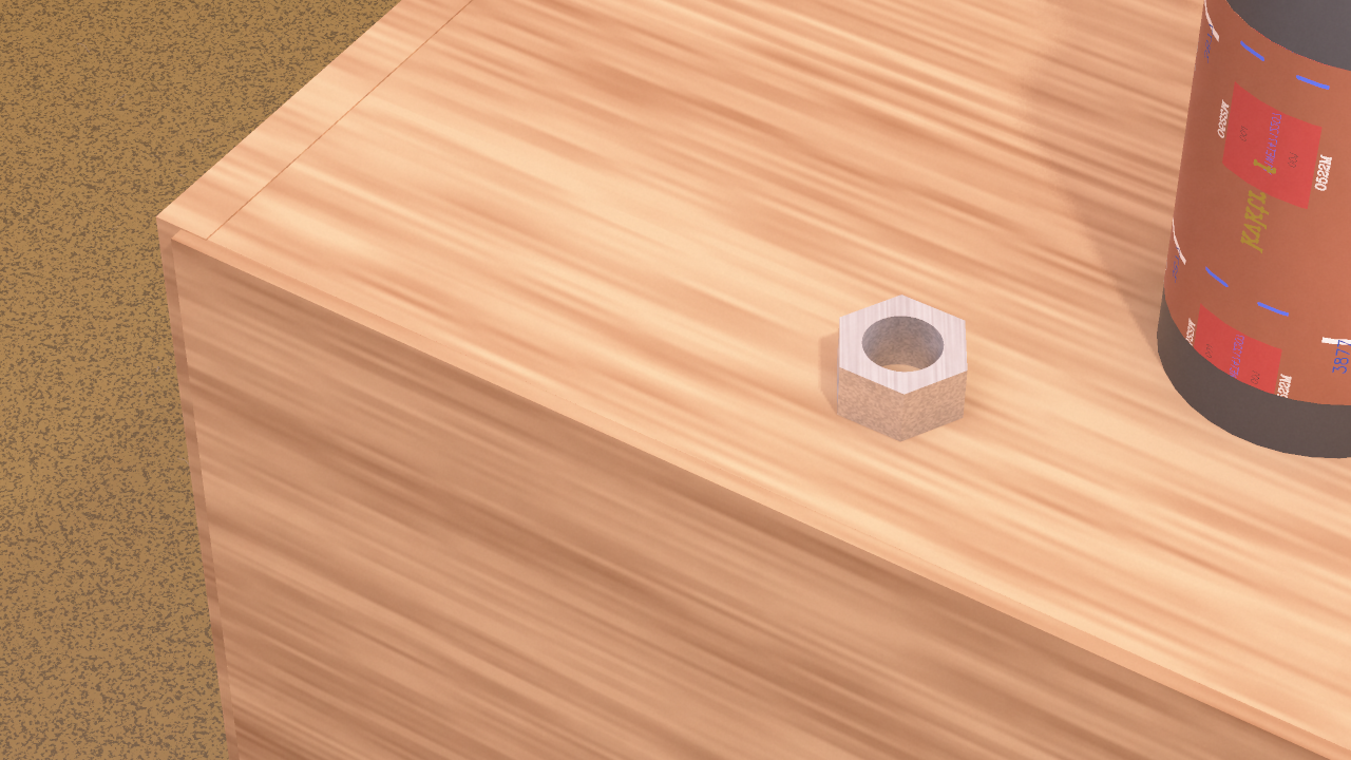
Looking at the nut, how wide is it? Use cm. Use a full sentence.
The nut measures 2.6 cm across.
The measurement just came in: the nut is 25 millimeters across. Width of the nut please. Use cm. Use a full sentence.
The width of the nut is 2.5 cm.
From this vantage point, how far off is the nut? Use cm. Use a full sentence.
The nut sits 66.3 cm from the camera.
